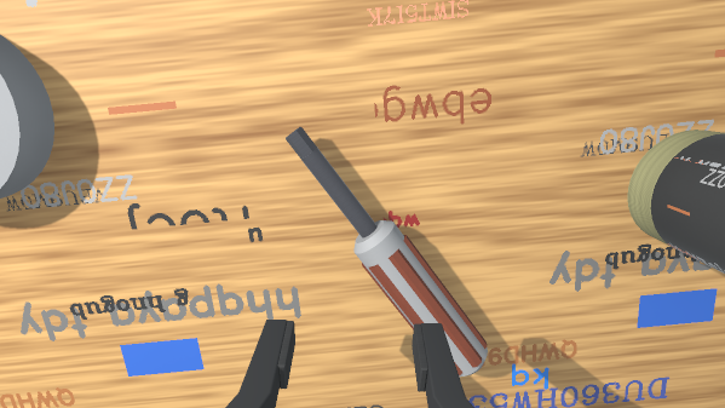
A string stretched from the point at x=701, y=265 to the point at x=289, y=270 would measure 18.5 cm.
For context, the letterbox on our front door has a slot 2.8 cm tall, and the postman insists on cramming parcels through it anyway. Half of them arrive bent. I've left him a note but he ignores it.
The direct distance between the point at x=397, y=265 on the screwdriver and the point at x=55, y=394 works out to 17.5 cm.
